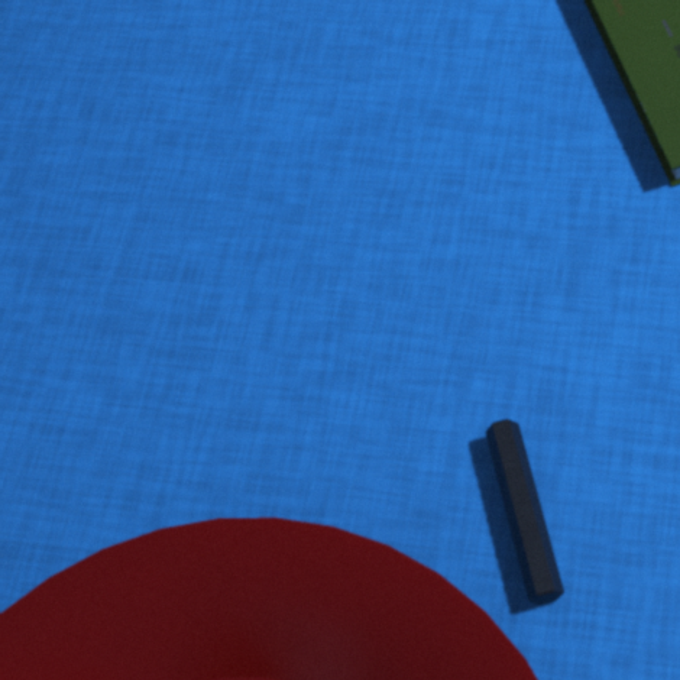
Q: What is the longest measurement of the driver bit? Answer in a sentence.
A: The span of the driver bit along its longest direction is 50 mm.
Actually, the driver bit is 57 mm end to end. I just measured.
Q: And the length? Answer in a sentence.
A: Along its longest axis, the driver bit measures 57 mm.
